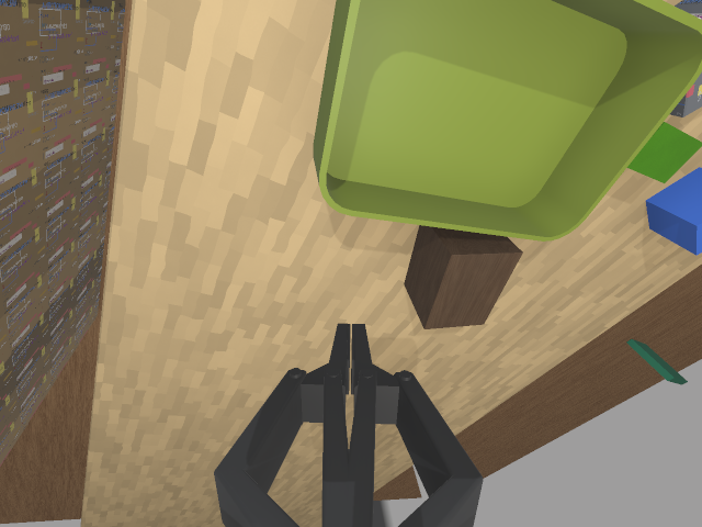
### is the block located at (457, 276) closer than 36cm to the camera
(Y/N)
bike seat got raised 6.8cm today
Y

